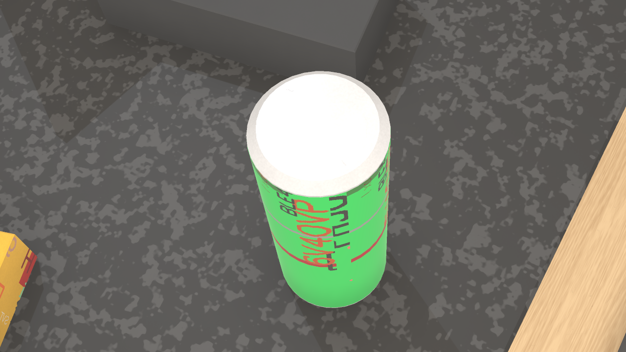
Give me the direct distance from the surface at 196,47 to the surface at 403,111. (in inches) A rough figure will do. 5 inches.
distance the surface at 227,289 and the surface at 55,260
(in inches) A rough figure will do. 4 inches.
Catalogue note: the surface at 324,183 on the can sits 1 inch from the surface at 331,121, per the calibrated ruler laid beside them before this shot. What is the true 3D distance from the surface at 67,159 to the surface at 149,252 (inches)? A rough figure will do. 3 inches.
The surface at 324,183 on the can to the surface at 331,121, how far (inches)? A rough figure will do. 1 inch.
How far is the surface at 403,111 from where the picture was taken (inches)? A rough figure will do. 18 inches.
